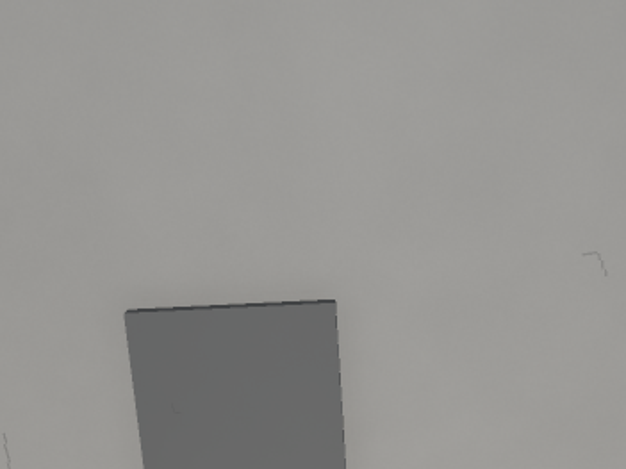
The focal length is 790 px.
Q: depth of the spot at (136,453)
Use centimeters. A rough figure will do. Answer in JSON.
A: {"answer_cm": 19}
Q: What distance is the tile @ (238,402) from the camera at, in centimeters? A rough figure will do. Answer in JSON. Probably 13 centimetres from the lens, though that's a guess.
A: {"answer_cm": 18}
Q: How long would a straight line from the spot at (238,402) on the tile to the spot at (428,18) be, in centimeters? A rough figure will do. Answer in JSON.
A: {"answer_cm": 10}
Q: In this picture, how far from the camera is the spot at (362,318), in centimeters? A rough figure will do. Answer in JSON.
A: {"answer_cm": 18}
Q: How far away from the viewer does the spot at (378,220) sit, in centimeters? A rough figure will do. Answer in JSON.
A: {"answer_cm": 18}
